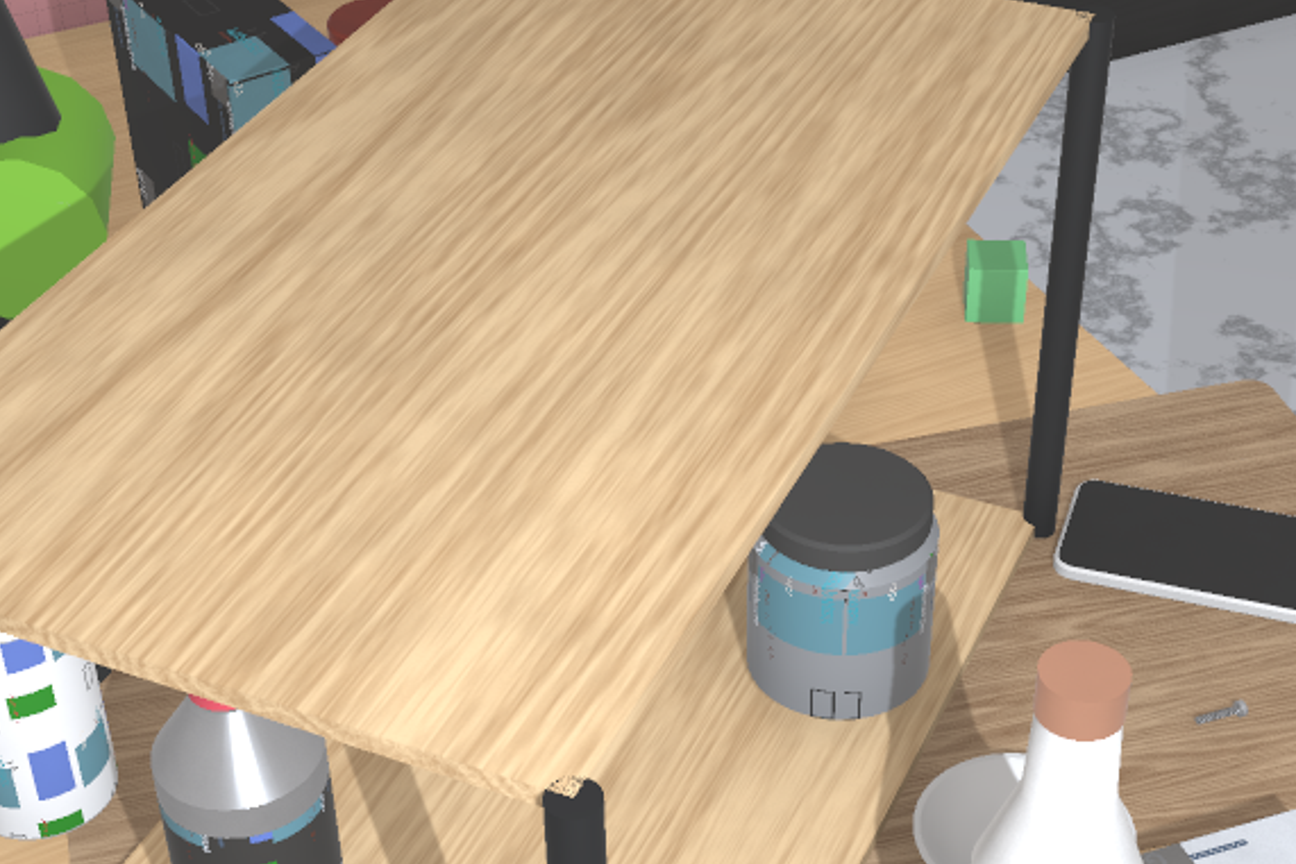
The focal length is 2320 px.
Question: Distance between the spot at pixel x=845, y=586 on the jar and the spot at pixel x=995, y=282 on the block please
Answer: 36.2 centimeters

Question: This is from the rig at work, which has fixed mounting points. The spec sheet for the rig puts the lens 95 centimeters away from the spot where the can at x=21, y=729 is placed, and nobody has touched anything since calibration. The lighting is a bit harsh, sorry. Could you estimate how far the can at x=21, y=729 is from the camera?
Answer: 95 centimeters

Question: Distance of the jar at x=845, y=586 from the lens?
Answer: 97.4 centimeters

